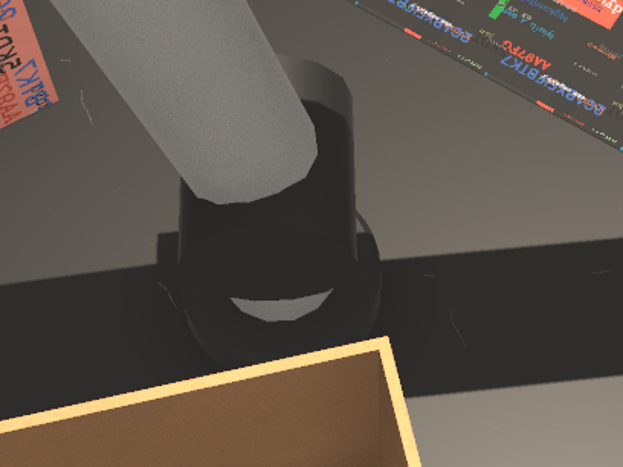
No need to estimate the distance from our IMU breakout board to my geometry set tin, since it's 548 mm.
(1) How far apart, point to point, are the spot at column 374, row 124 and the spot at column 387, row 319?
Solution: 122 mm.
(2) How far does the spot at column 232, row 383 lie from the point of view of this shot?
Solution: 647 mm.
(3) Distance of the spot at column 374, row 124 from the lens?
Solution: 889 mm.
